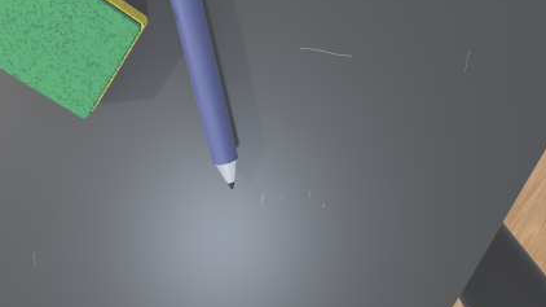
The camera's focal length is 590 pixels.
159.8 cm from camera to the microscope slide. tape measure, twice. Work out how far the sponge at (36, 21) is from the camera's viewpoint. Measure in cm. approximately 30.3 cm
